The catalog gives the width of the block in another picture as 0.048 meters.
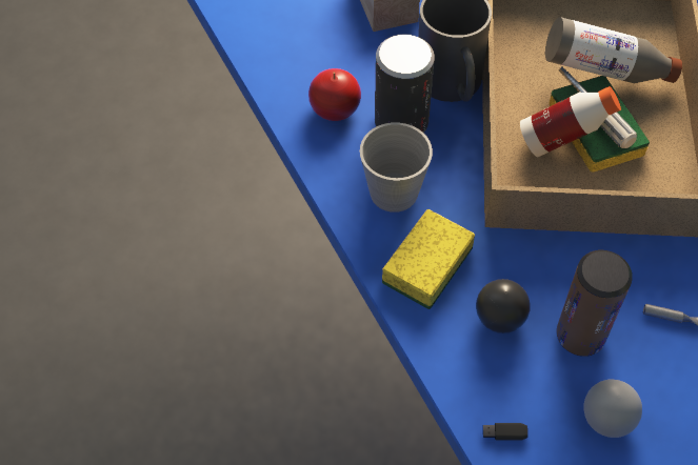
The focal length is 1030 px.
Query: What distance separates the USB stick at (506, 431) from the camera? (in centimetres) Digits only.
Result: 102.1
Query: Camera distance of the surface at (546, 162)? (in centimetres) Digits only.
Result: 120.8
